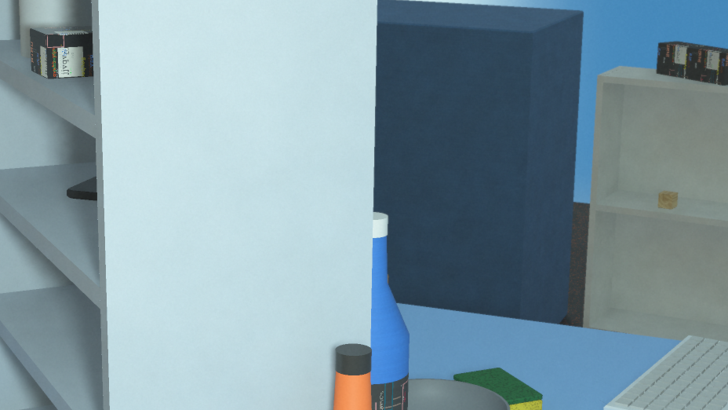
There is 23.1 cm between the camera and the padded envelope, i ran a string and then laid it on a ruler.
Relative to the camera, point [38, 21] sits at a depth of 137.5 cm.
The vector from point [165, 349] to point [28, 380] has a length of 51 cm.
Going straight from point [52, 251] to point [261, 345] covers 21.4 cm.
